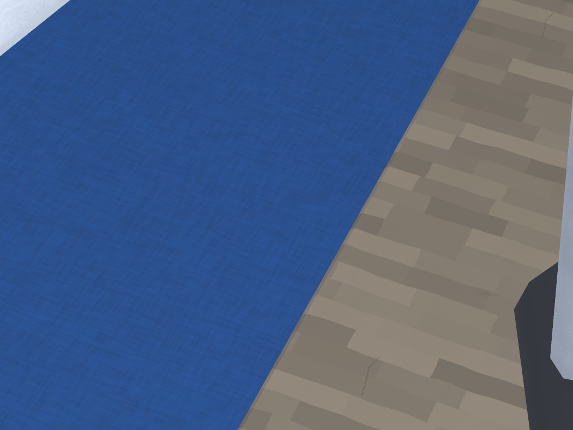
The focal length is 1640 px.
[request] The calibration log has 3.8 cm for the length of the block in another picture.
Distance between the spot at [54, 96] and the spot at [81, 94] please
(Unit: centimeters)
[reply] Straight line: 3.7 centimeters.
